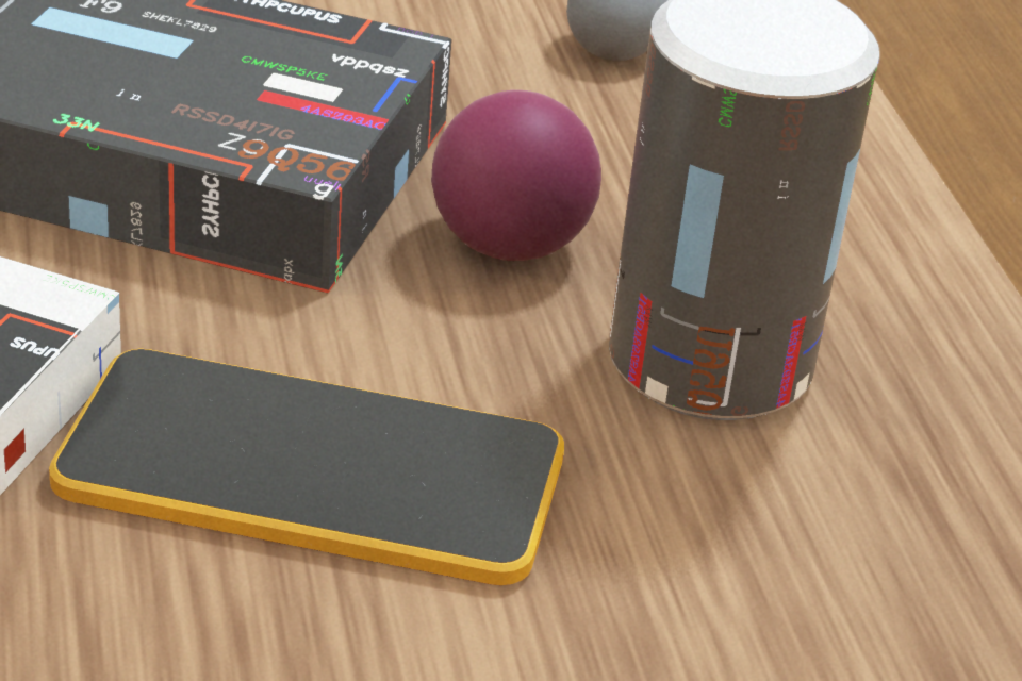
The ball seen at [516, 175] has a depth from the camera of 69 centimetres.
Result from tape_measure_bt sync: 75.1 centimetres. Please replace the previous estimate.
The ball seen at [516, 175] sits 75.1 centimetres from the camera.
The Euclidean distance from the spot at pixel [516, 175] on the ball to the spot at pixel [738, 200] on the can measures 10.8 centimetres.
